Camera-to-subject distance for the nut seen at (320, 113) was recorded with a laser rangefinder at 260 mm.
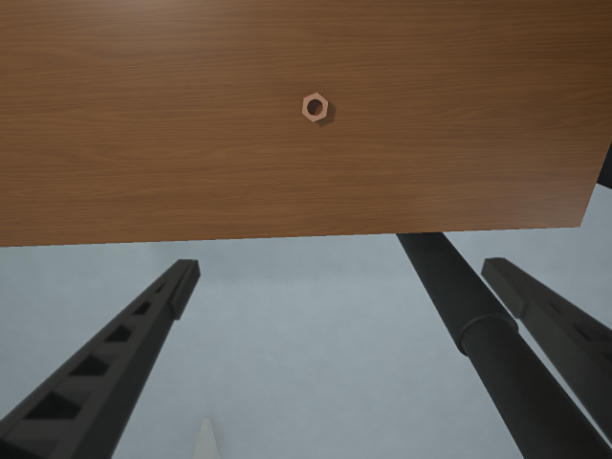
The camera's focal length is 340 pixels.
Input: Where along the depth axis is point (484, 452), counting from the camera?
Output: Point (484, 452) is at a depth of 1595 mm.
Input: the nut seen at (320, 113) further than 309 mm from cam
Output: no
